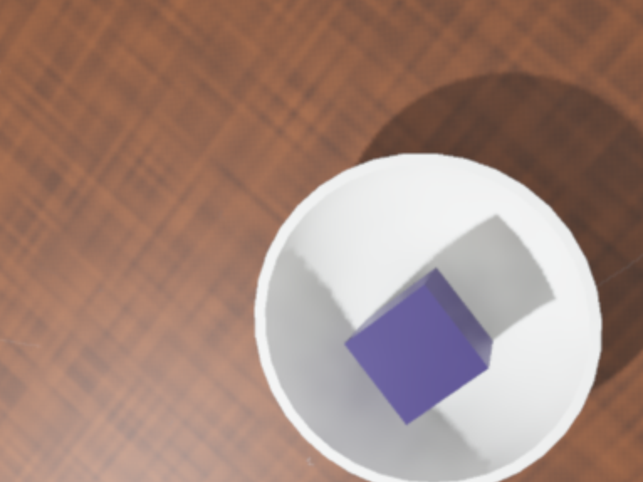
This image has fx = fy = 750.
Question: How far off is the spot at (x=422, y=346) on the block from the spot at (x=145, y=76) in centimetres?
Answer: Roughly 13.3 cm.

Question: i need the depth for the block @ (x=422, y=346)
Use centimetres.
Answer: It's roughly 21.2 cm from the lens.

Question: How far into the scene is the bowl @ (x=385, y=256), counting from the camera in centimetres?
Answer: That's 24.2 cm.

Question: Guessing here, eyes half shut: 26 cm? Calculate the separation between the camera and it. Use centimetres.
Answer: Maybe 24.2 cm.

